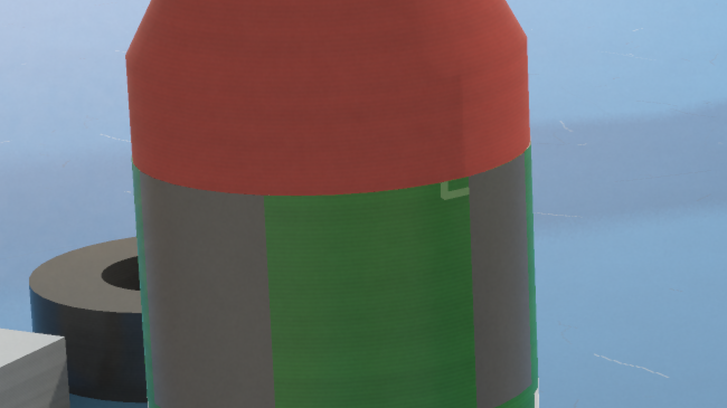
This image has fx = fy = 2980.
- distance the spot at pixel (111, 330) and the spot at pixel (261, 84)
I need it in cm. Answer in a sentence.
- The vector from the spot at pixel (111, 330) to the spot at pixel (261, 84) has a length of 20.9 cm.
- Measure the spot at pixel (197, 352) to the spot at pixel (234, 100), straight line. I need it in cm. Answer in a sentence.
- The spot at pixel (197, 352) and the spot at pixel (234, 100) are 3.8 cm apart.
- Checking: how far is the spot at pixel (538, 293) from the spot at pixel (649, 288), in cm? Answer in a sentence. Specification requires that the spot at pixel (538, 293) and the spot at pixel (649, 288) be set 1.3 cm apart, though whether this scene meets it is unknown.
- Measured in 3D, the distance from the spot at pixel (538, 293) to the spot at pixel (649, 288) is 2.5 cm.
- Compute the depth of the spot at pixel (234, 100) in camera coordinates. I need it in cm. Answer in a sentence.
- The z-distance from the camera to the spot at pixel (234, 100) is 40.3 cm.
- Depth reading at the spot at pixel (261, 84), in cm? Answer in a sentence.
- The depth of the spot at pixel (261, 84) is 40.1 cm.
